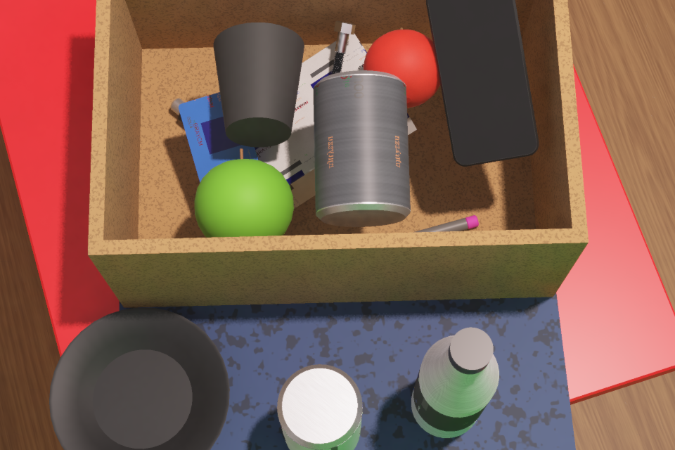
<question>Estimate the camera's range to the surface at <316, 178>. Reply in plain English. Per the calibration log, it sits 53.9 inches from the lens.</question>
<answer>The scene depth at the surface at <316, 178> is 53.9 inches.</answer>
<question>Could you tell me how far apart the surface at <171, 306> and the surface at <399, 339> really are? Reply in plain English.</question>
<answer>The distance from the surface at <171, 306> to the surface at <399, 339> is 11 inches.</answer>
